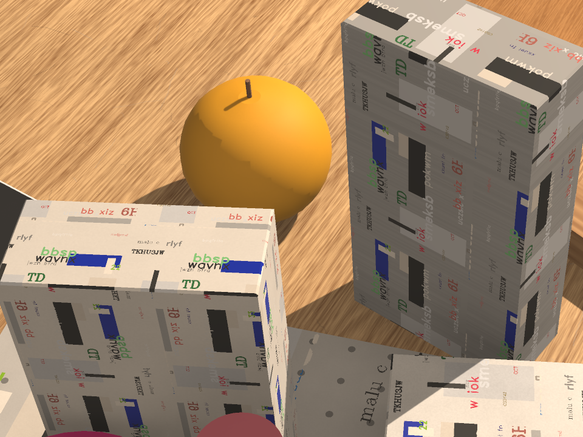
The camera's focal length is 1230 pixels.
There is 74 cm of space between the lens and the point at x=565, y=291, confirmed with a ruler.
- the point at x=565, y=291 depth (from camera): 74 cm
